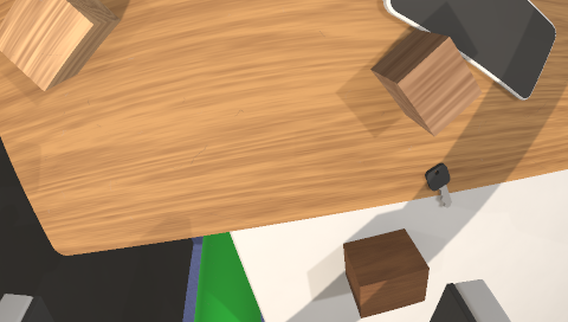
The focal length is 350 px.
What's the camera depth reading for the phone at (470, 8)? Roughly 19.9 centimeters
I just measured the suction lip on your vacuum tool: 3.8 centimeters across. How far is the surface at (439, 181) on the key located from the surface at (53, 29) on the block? Roughly 27.2 centimeters
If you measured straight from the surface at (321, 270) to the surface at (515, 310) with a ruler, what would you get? Roughly 30.2 centimeters
